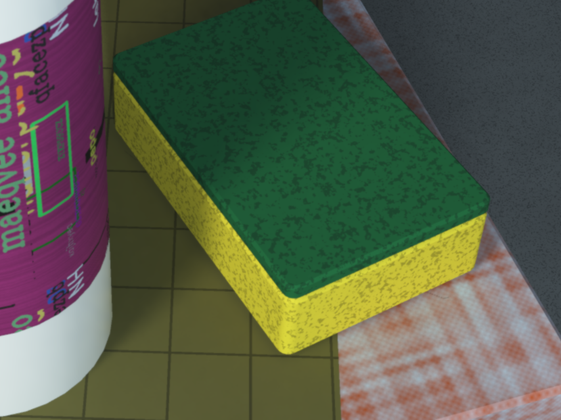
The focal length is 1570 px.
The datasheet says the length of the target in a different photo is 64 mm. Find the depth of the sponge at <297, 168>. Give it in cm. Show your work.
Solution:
Physical size ≈ 11.8 cm
Edges: (199, 22), (404, 300)
Size in pixels = √((404 − 199)² + (300 − 22)²) = 345 px
Depth = focal length × physical size / size in pixels = 1570 × 11.8 / 345 = 53.7 cm
